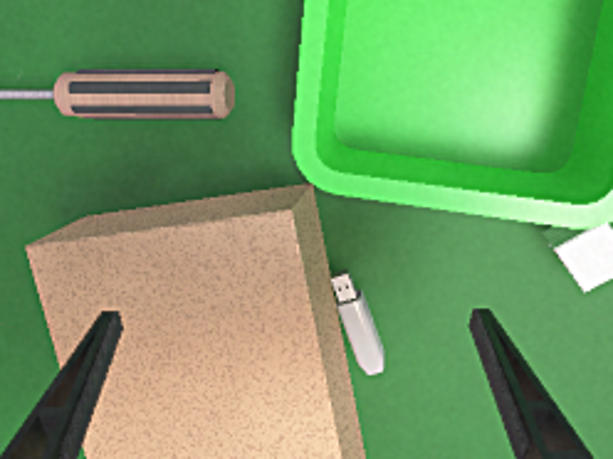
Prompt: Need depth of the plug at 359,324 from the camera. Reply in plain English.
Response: Depth: 24.1 centimetres.

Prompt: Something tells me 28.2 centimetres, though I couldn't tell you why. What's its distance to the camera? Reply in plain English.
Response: Its depth is about 24.1 centimetres.

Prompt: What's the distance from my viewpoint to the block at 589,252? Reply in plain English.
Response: That's 20.2 centimetres.

